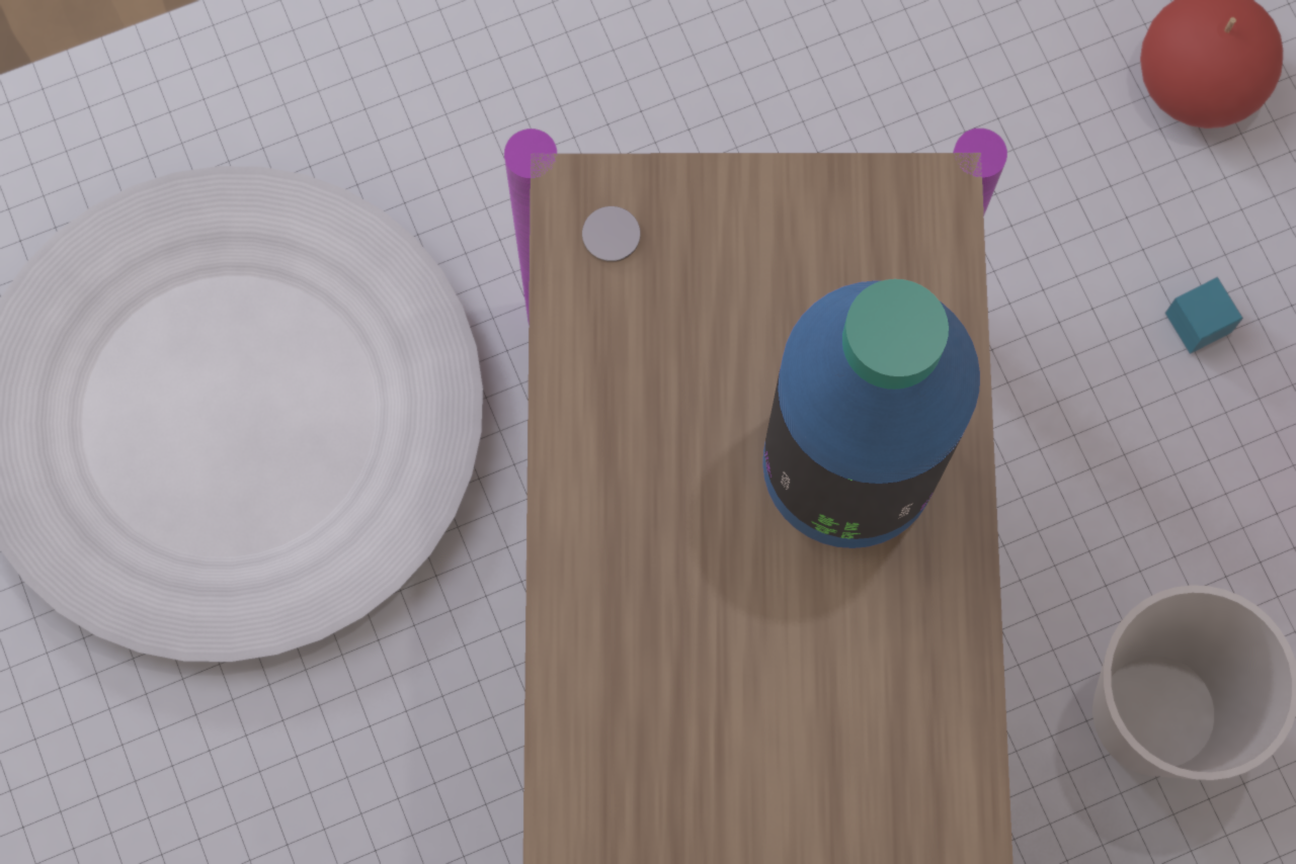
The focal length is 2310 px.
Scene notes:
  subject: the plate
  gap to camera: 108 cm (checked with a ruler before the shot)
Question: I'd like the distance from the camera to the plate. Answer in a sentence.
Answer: The camera is 108 cm from the plate.

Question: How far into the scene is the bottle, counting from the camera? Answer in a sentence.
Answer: The depth is 73 cm.

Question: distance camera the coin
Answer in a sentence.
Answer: The depth is 89 cm.

